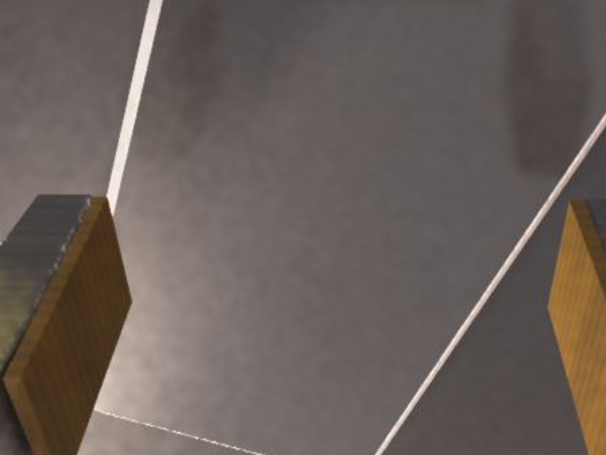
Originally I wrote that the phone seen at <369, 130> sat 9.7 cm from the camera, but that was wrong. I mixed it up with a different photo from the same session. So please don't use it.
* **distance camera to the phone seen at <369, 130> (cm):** 12
